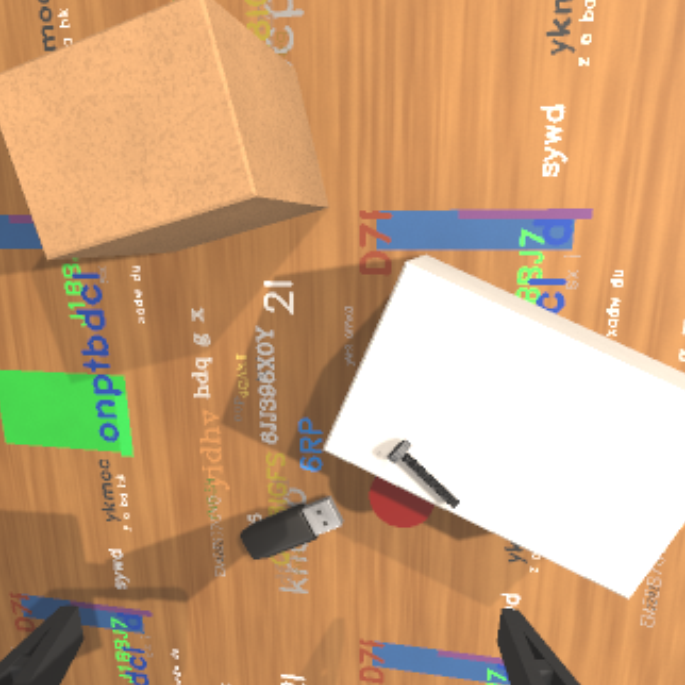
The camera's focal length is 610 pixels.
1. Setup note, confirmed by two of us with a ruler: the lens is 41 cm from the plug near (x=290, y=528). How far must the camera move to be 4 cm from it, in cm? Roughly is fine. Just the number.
37
